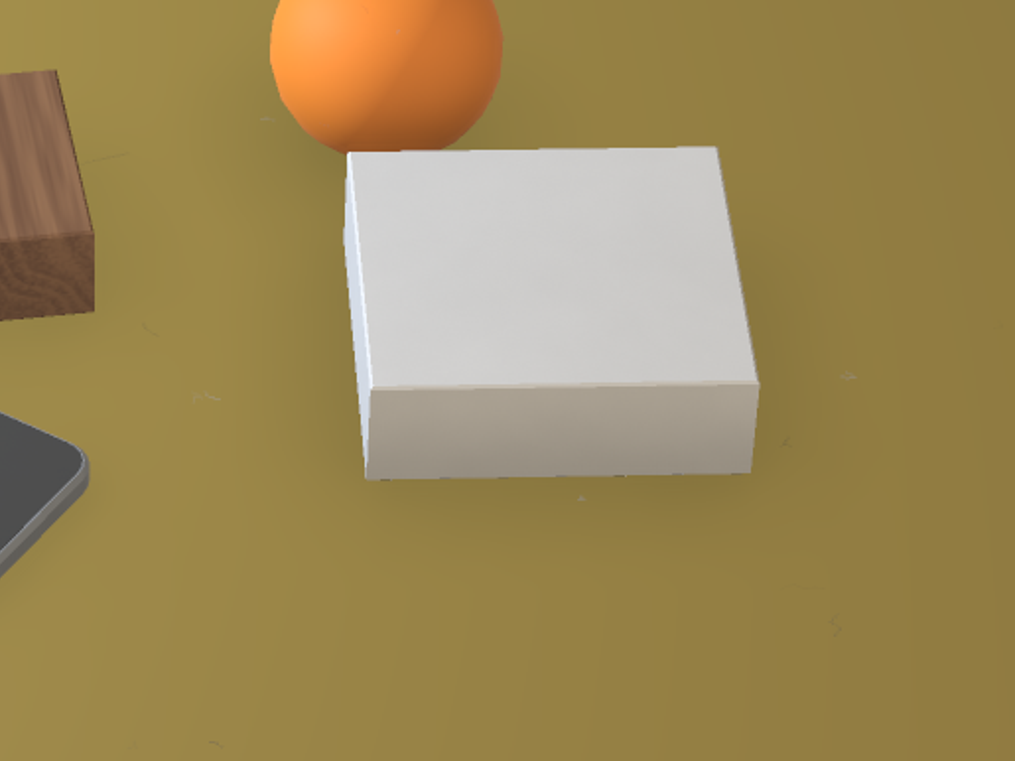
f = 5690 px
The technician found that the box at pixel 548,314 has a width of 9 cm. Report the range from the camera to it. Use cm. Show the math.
Real size: about 9.0 cm (your figure)
Edge pixels: (352, 316), (746, 309)
Size in pixels = sqrt((746 - 352)^2 + (316 - 309)^2) = 394 px
Depth = focal length * real size / size in pixels = 5690 * 9.0 / 394 = 130.0 cm
